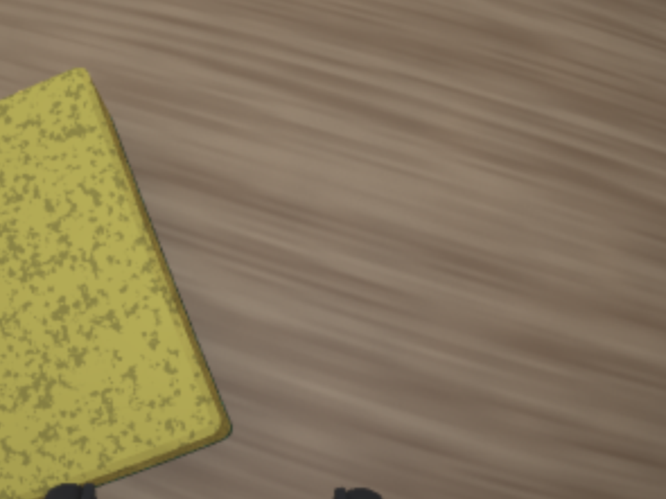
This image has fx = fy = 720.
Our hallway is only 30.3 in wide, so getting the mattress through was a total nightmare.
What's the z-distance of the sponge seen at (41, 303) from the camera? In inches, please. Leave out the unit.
6.9
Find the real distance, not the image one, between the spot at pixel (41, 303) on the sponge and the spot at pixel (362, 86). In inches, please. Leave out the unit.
4.9
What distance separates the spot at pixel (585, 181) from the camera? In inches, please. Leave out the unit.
9
